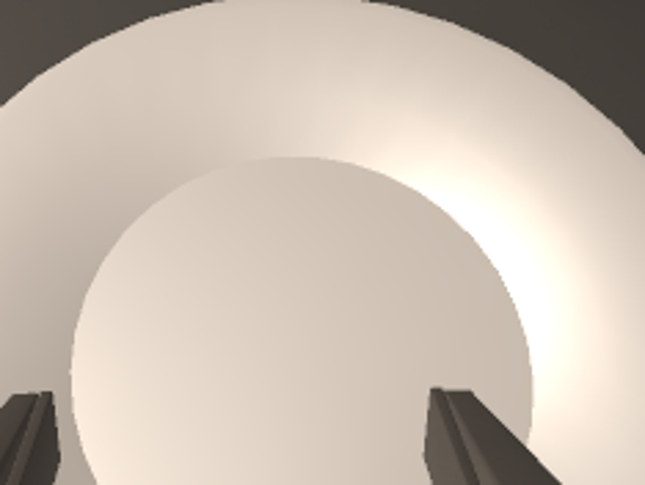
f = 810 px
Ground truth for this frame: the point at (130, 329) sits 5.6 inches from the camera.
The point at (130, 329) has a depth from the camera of 5.6 inches.
